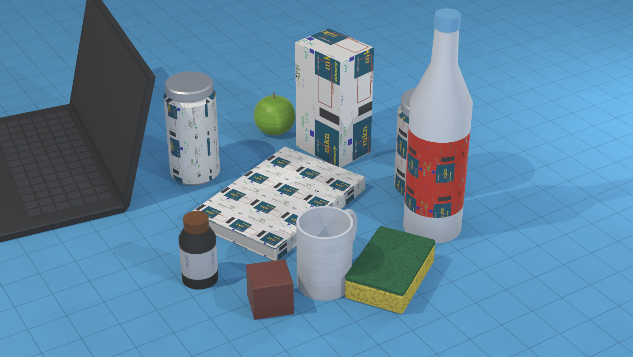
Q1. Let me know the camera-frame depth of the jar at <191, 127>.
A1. about 4.6 feet

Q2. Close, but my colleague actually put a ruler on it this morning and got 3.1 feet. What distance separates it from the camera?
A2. 3.1 feet

